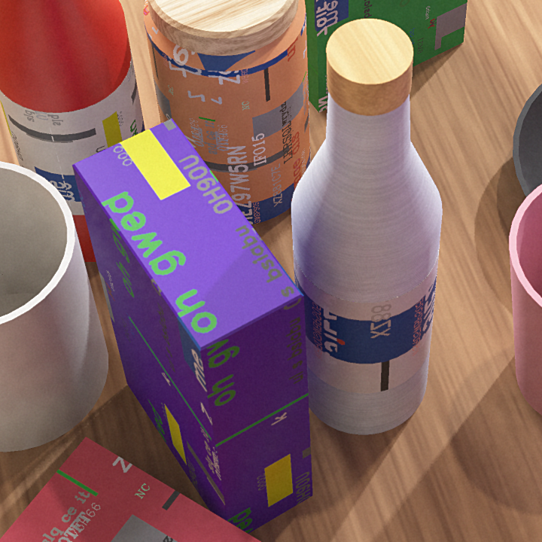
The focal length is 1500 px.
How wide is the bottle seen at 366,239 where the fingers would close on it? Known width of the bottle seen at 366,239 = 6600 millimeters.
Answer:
Roughly 58 millimeters. The 6600 millimeters figure must have the wrong number or unit.
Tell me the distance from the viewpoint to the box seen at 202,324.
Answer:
525 millimeters
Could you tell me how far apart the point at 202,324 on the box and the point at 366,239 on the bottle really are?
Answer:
77 millimeters
